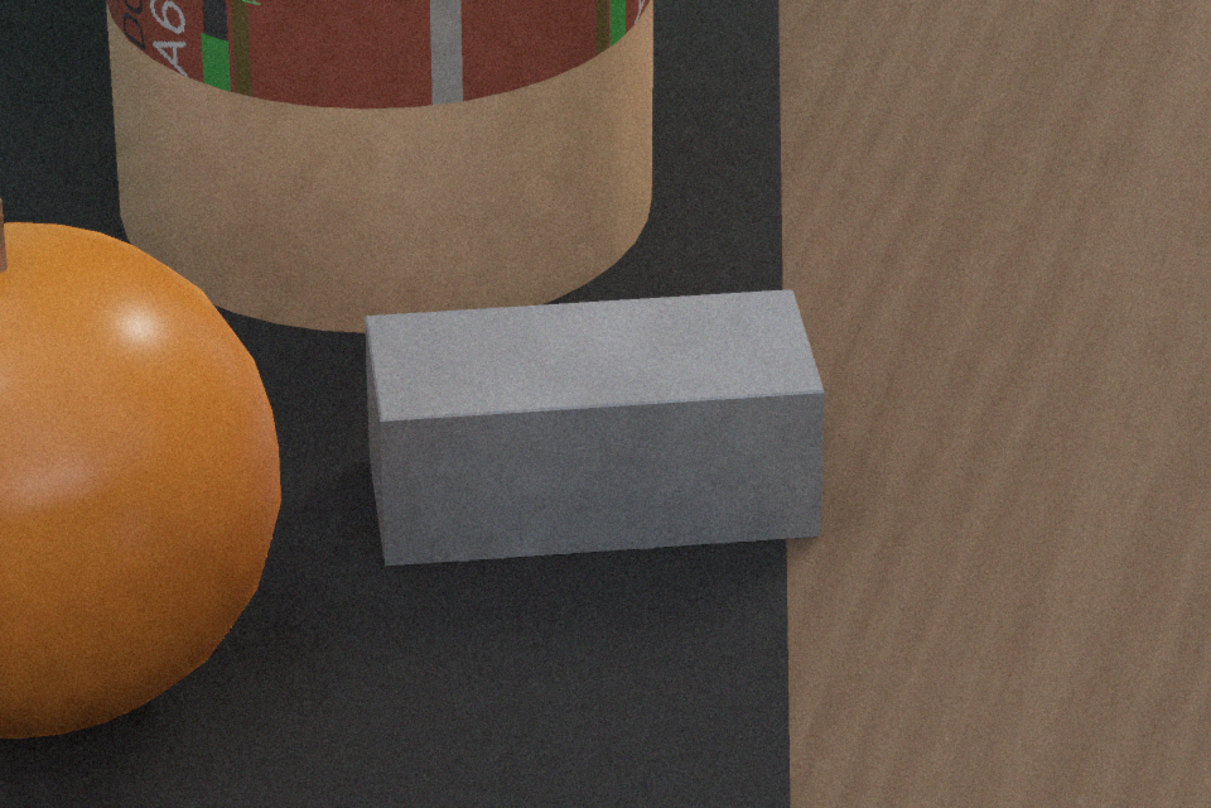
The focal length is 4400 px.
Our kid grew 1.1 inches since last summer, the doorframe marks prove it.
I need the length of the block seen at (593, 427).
That's around 2.6 inches.
